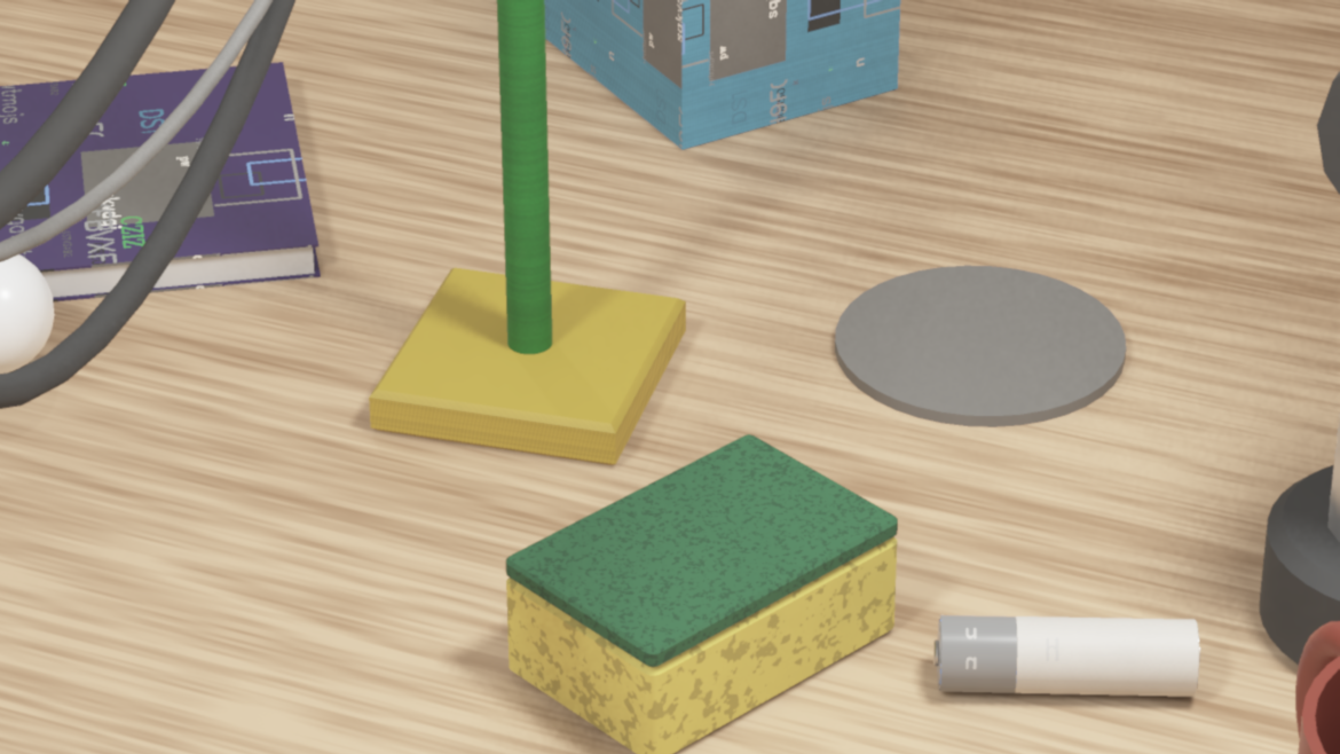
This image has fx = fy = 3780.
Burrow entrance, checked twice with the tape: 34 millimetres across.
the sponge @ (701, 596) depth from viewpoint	1014 millimetres.
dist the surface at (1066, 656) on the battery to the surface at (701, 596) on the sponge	102 millimetres.
